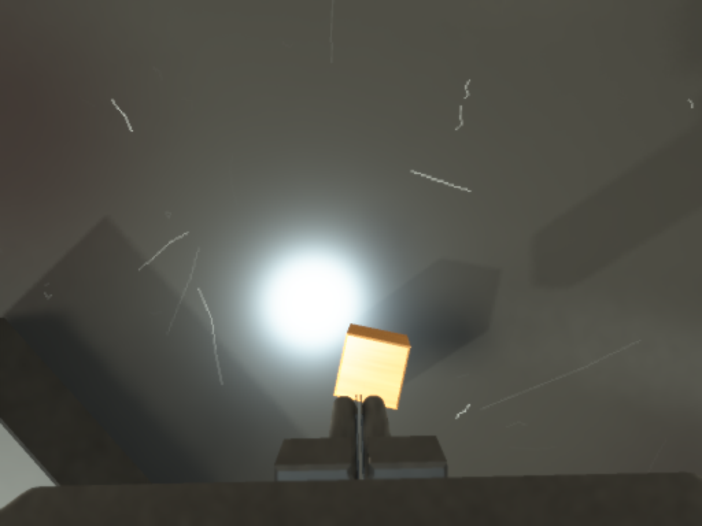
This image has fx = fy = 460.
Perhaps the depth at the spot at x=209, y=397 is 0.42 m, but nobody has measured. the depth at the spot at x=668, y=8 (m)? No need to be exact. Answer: approx. 0.2 m
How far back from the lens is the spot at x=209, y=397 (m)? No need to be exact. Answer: approx. 0.22 m
